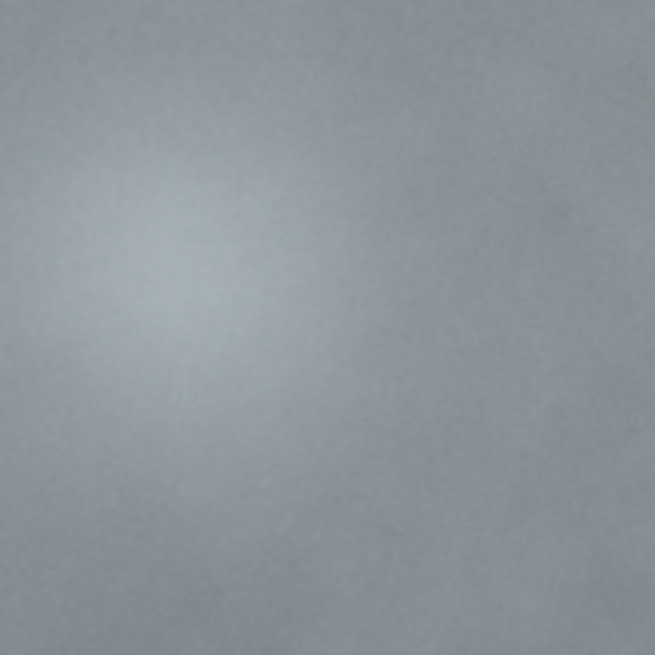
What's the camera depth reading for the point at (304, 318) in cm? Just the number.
10.3
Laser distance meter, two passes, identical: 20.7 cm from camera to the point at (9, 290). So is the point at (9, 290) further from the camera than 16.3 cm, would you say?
yes
